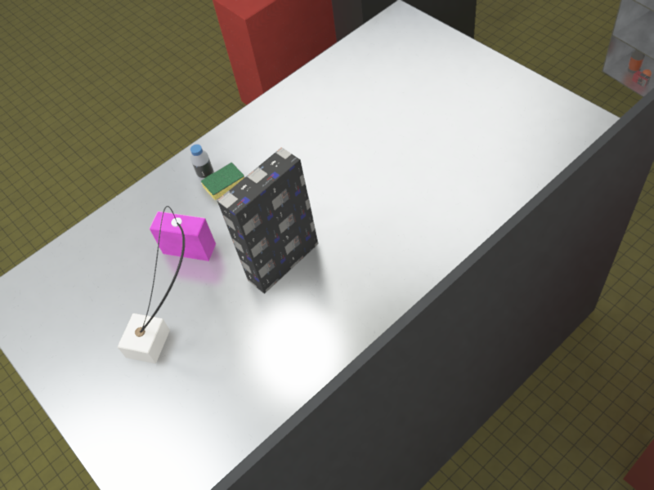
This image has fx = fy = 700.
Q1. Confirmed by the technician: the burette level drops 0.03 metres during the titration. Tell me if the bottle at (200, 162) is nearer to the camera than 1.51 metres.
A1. Nope.

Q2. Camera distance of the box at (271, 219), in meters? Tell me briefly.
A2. Estimated at 1.5 metres.

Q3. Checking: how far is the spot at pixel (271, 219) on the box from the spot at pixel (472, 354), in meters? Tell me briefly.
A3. ~0.62 metres

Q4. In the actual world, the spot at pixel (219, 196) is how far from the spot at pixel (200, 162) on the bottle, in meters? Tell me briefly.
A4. Around 0.1 metres.

